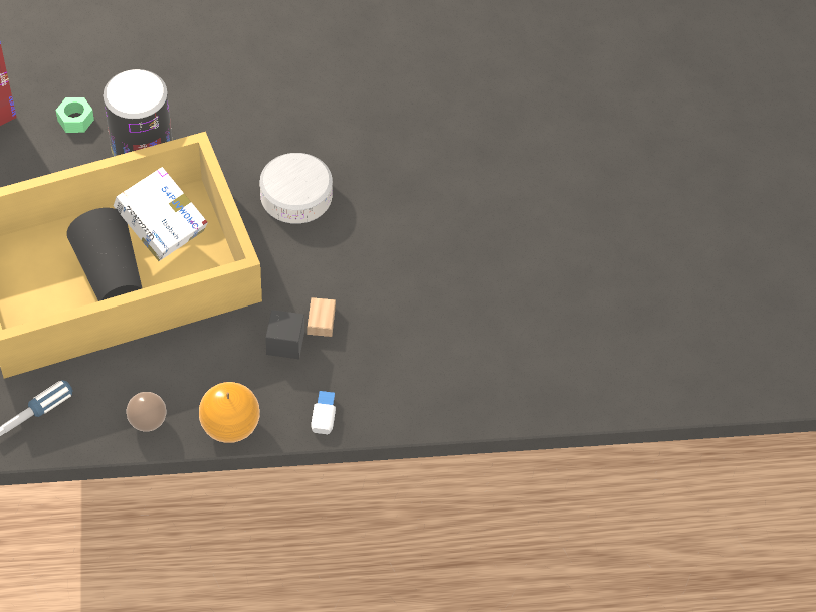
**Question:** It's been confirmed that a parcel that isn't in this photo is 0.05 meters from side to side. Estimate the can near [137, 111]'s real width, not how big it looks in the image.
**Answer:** Around 0.07 meters.

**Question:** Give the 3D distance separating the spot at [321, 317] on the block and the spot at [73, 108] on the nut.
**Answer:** Around 0.43 meters.

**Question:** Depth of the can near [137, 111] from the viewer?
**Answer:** Around 2.05 meters.

